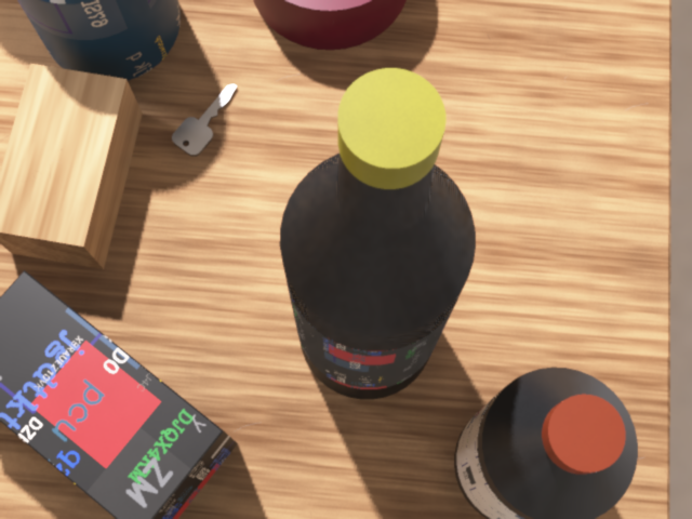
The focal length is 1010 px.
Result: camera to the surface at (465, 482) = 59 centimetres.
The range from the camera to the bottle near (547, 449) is 45 centimetres.
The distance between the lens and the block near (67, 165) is 62 centimetres.
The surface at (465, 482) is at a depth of 59 centimetres.
